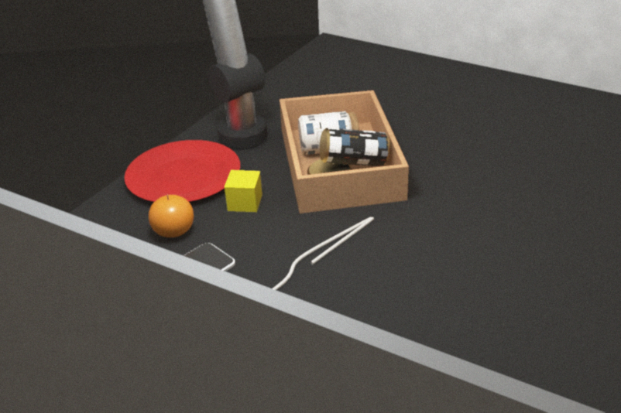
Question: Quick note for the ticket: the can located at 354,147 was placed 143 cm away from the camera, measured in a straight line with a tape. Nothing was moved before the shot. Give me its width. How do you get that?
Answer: Depth ≈ 143.0 cm (given)
Edge pixels: (353, 164), (355, 130)
Span in the image = √((355 − 353)² + (164 − 130)²) = 34 px
Focal length ≈ 720 px
True span = depth × span in the image / focal length = 143.0 × 34 / 720 = 6.8 cm
